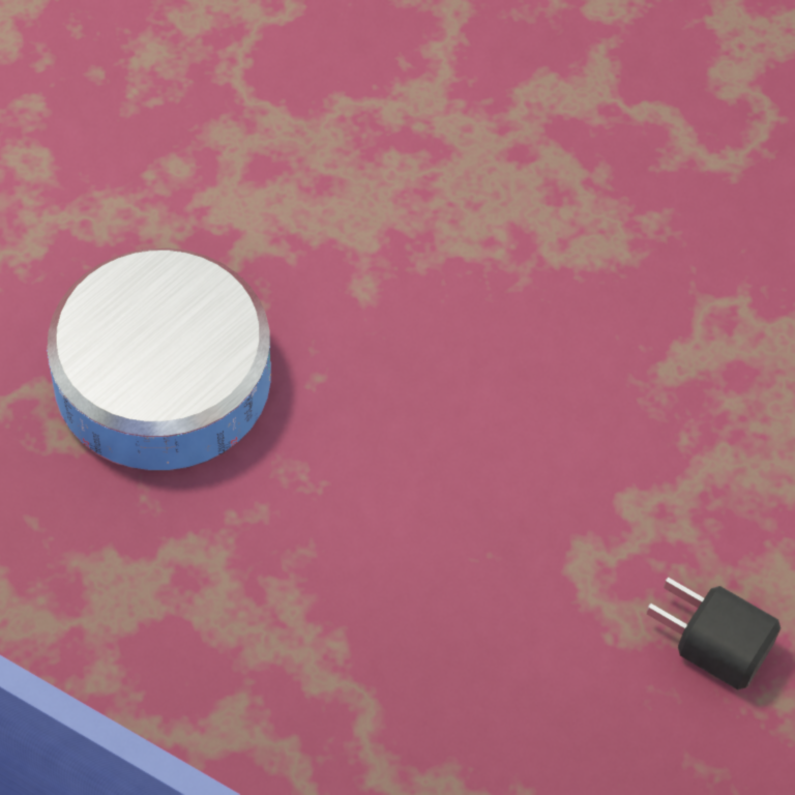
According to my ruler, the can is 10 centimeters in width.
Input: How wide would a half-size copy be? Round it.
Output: That comes to 5 centimeters.
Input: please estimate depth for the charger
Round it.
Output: The depth is 93 centimeters.
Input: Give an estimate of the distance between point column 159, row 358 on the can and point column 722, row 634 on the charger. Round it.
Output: Straight line: 28 centimeters.
